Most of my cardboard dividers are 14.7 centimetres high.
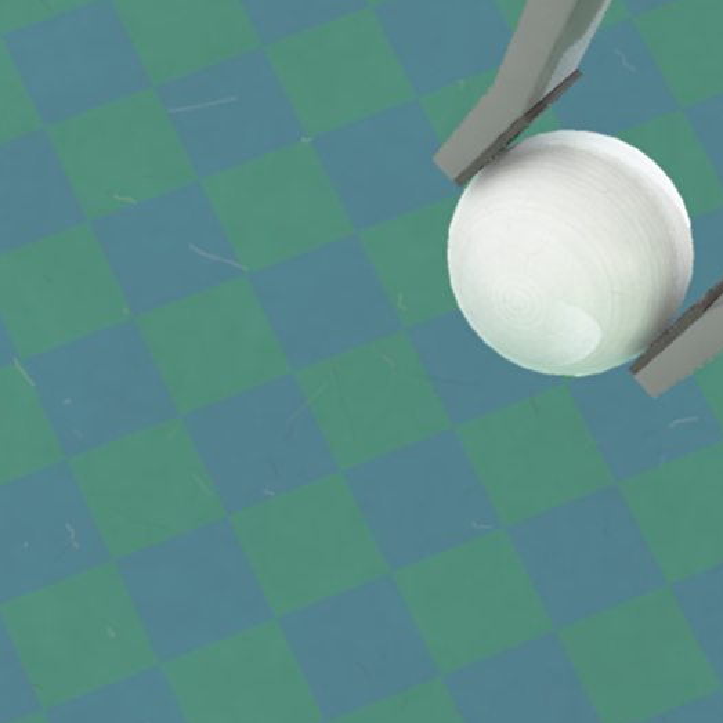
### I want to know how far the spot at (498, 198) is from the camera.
86.9 centimetres

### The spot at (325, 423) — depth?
200 centimetres

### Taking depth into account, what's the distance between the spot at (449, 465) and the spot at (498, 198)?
112.4 centimetres

